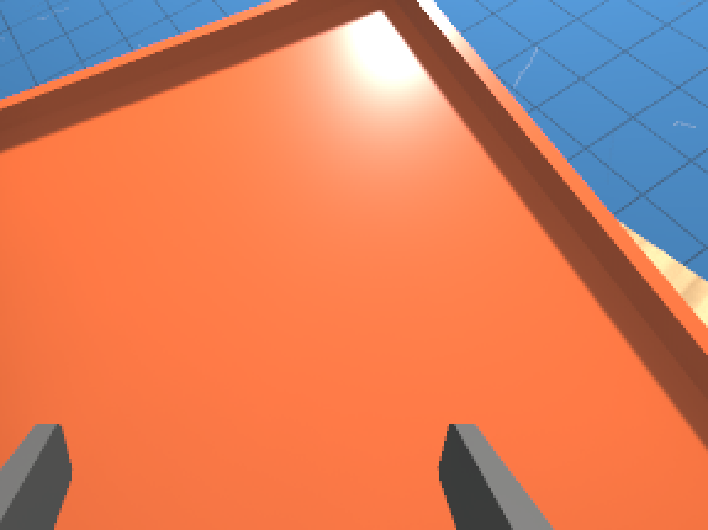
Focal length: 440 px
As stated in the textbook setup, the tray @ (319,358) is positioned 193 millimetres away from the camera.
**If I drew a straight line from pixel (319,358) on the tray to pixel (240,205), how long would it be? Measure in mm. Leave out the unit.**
82

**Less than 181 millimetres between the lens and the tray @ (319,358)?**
No

